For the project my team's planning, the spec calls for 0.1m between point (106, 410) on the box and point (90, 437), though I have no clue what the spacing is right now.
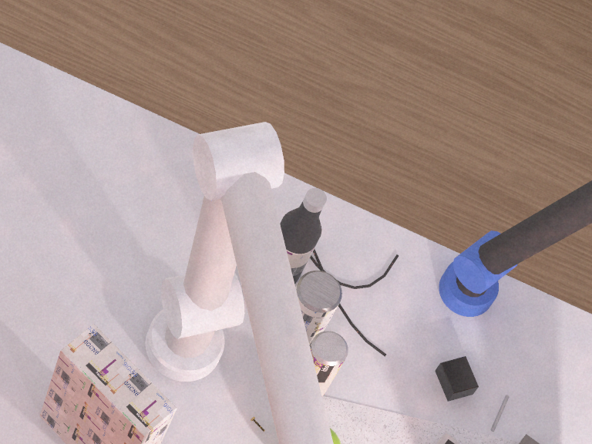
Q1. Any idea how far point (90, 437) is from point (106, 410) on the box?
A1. 0.11m.

